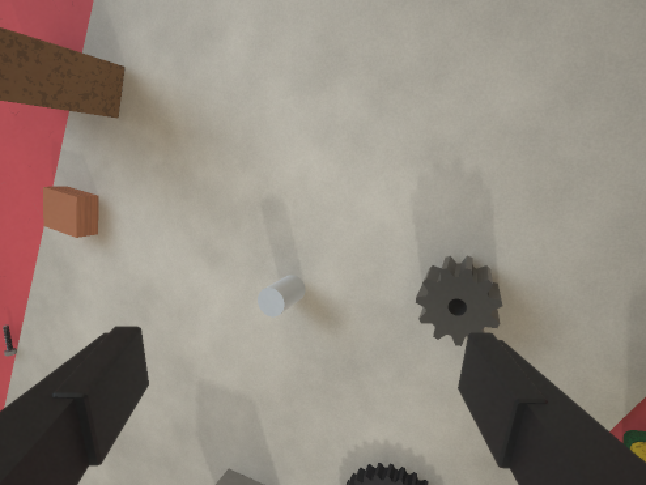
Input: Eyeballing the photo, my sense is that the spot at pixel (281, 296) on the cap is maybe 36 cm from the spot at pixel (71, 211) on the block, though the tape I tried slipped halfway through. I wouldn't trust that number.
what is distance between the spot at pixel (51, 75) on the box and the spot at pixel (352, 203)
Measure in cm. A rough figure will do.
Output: 15 cm
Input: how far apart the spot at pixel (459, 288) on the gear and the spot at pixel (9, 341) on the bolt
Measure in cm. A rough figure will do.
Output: 34 cm
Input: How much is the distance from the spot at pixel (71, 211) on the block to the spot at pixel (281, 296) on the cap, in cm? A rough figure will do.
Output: 15 cm
